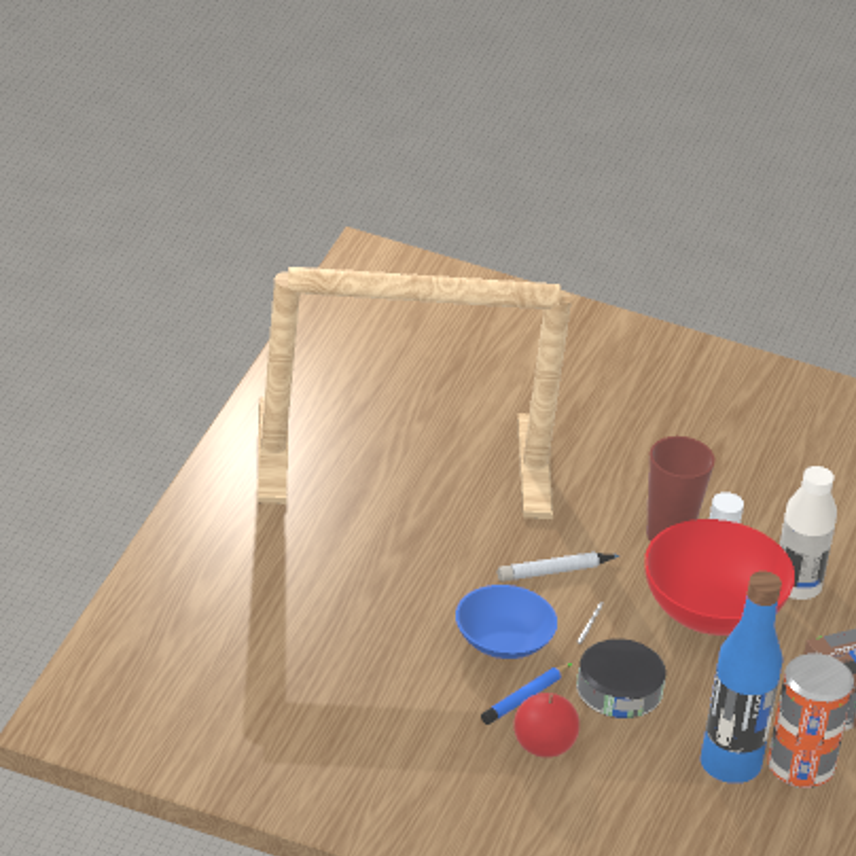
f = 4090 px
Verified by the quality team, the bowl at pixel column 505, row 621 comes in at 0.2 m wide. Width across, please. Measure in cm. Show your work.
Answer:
Actual span ~ 20.0 cm (given)
No estimate is needed, so the answer is 20.0 cm.
